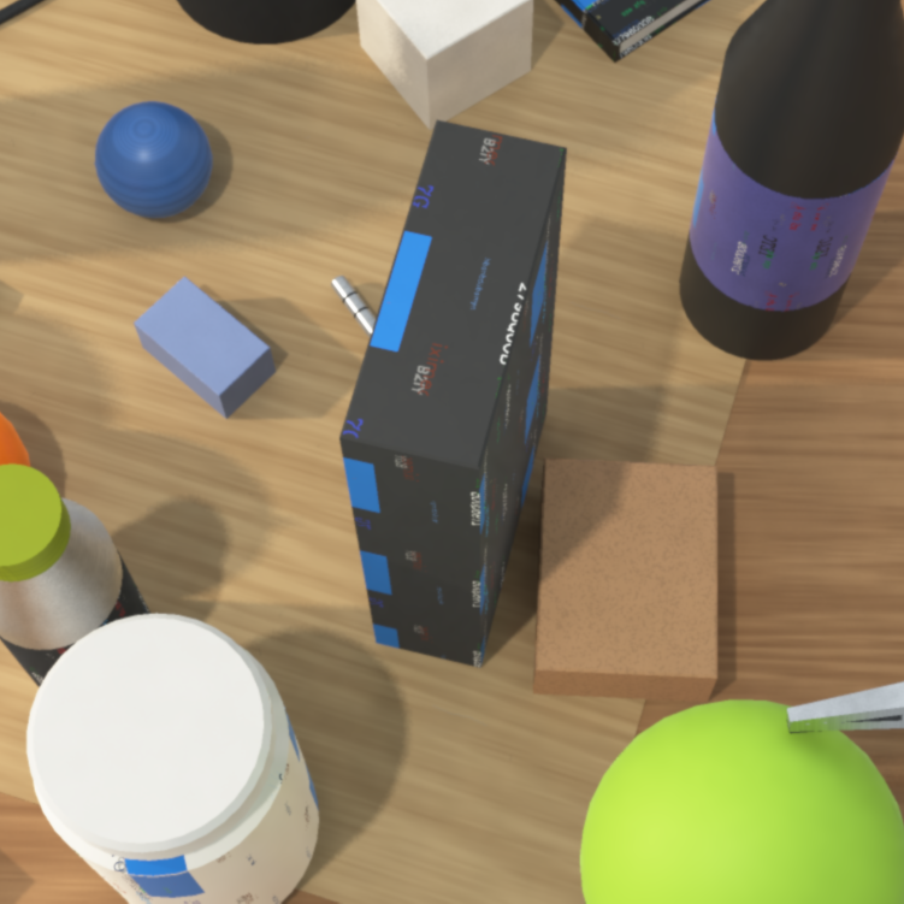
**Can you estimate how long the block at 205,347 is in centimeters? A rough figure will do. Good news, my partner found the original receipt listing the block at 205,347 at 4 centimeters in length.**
4 centimeters

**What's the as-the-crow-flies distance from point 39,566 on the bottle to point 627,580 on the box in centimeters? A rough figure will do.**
Approximately 17 centimeters

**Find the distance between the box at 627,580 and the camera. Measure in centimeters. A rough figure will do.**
Approximately 52 centimeters

